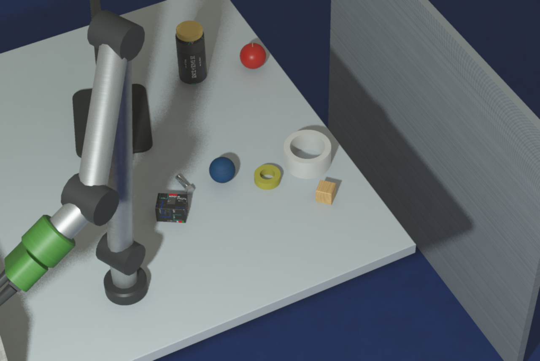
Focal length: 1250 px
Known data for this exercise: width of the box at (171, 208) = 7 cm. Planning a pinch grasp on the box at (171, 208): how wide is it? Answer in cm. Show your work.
True span ≈ 7.0 cm (given)
No estimate is needed, so the answer is 7.0 cm.
